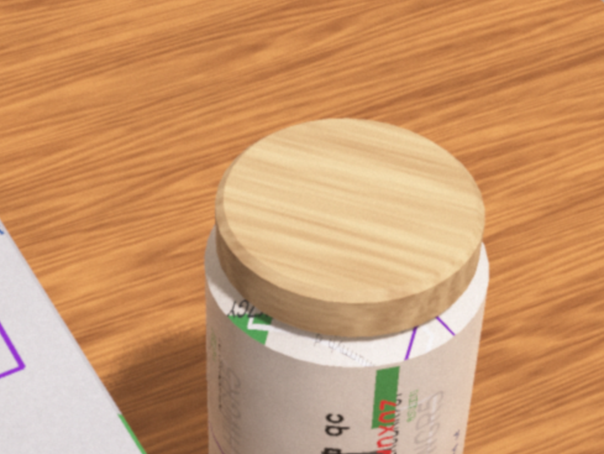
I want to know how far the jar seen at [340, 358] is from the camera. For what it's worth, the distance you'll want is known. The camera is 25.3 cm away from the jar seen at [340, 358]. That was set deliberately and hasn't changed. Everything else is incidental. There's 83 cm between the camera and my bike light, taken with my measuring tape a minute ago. 25.3 cm
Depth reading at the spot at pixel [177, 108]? 43.6 cm
